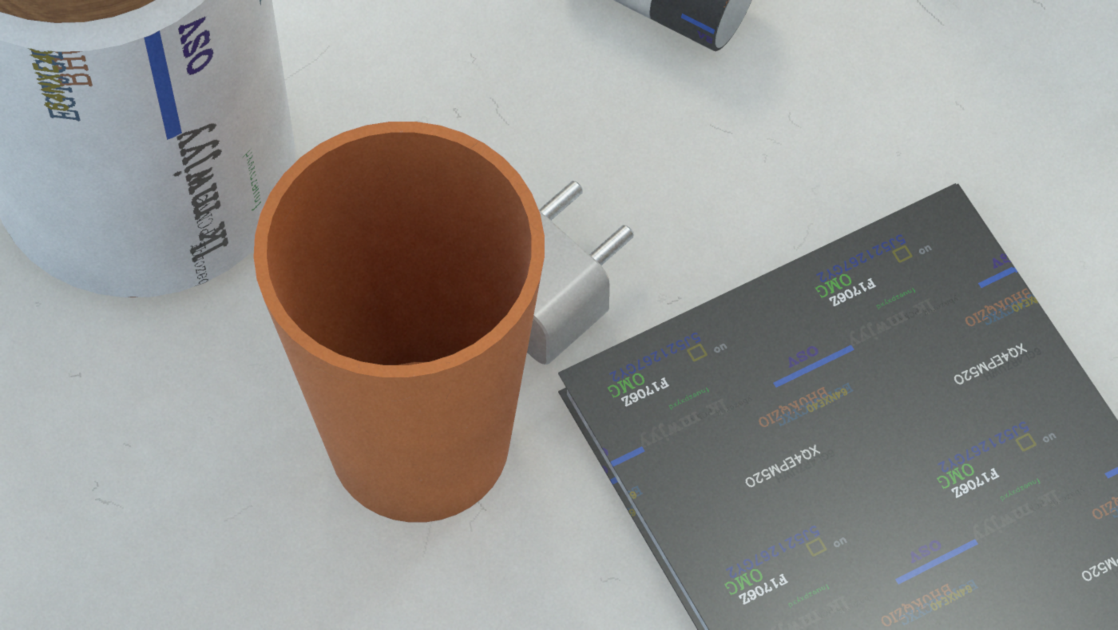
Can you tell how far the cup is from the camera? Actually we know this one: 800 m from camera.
800 m can't be right. It looks like about 798 millimeters.
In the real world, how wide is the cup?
64 millimeters.
